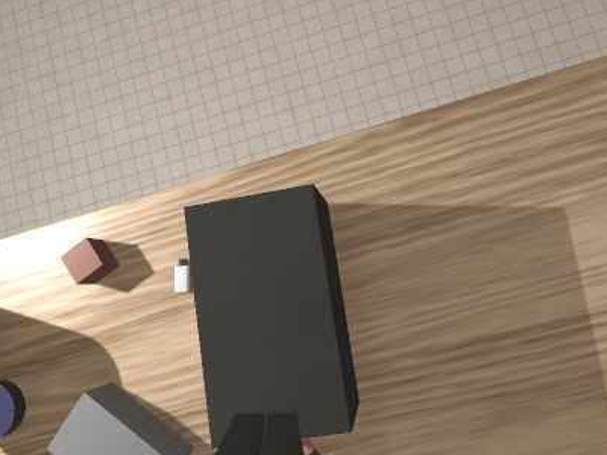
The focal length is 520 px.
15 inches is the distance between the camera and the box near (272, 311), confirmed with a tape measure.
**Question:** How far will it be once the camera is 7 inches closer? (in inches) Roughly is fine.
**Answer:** It works out to 8 inches.

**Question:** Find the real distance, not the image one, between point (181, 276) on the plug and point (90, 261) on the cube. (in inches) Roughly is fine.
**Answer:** It comes to 3 inches.

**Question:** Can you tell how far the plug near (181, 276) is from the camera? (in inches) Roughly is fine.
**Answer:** 19 inches.

